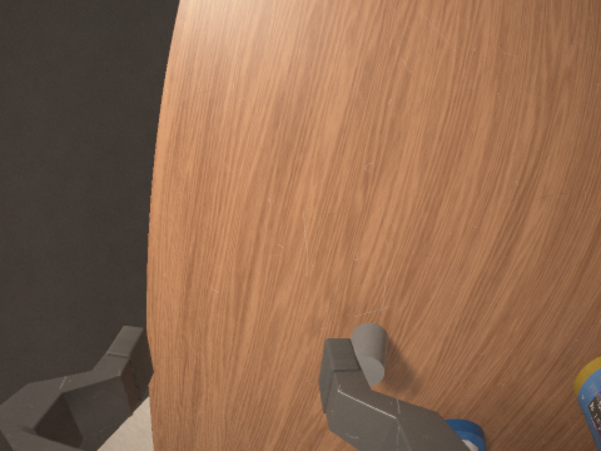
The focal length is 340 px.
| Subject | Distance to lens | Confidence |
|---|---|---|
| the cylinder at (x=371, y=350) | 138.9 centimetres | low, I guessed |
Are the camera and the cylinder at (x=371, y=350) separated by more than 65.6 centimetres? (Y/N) N.
